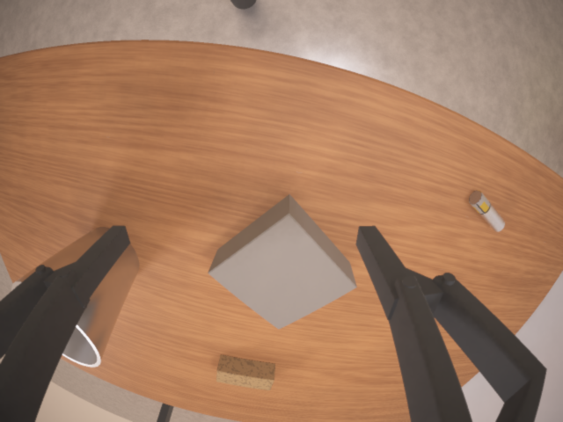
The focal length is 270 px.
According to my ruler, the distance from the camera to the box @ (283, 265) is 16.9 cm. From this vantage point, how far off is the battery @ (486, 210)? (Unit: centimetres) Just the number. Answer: 16.5
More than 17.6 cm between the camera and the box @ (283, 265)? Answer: no
